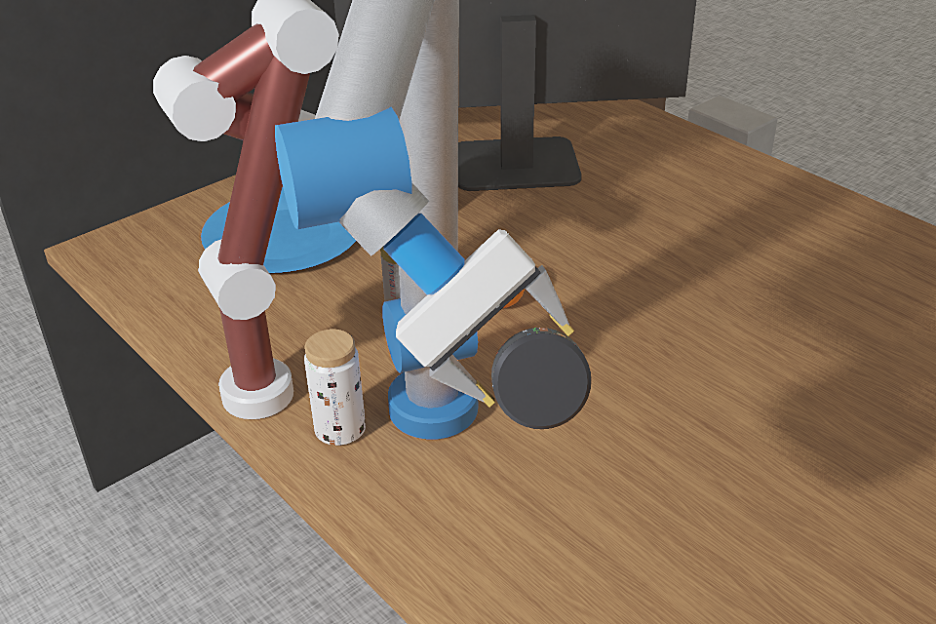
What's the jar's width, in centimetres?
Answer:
Approx. 6.2cm.
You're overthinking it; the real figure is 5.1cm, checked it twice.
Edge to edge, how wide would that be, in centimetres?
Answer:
5.1cm.
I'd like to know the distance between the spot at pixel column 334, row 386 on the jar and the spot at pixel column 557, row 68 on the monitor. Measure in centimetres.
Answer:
Approx. 64.7cm.
